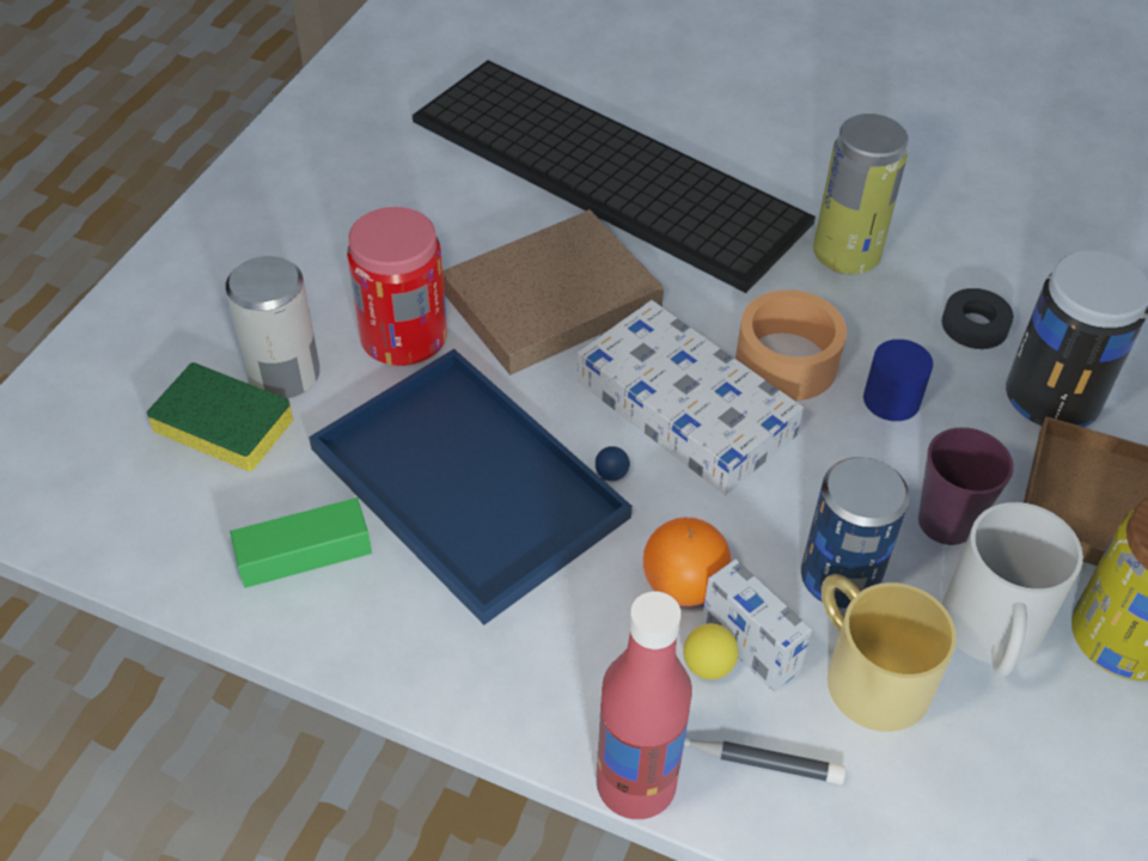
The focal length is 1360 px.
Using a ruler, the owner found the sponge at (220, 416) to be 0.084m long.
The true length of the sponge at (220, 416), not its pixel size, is 0.084m.
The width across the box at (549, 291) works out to 0.134m.
